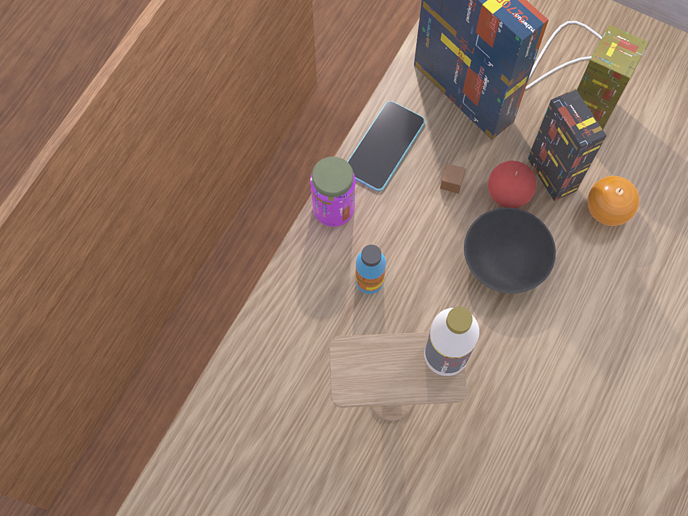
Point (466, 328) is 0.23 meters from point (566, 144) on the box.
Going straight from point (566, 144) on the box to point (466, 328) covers 0.23 meters.
